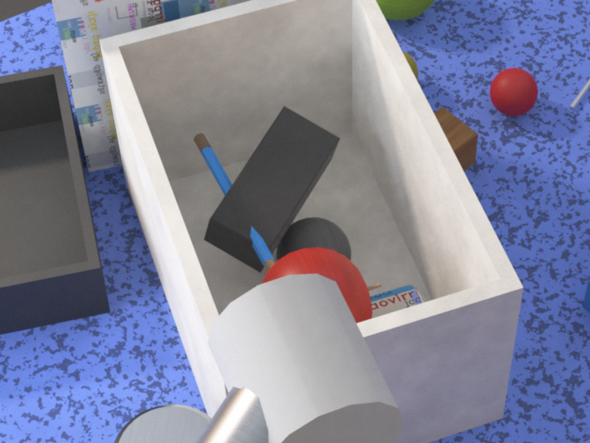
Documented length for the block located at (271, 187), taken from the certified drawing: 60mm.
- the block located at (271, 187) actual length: 60mm.
